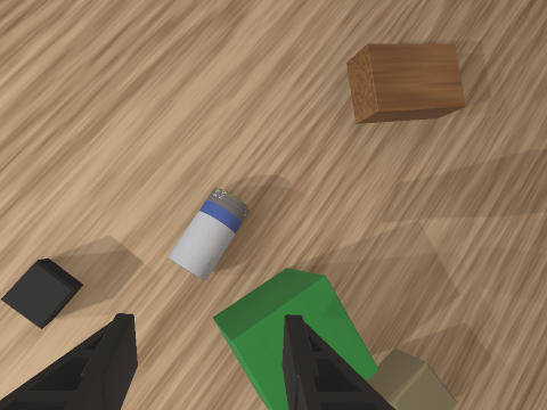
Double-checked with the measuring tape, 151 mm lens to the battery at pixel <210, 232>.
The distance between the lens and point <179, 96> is 171 mm.
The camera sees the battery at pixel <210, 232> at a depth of 151 mm.
